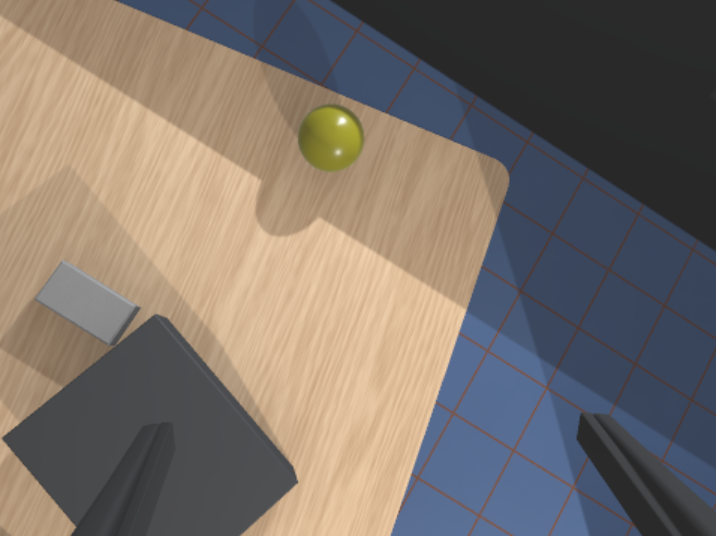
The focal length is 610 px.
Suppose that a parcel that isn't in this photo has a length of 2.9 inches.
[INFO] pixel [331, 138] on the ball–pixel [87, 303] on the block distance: 6.9 inches
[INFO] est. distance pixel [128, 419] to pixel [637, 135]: 25 inches
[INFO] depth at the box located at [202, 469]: 12.9 inches
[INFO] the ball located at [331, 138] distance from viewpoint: 14.6 inches
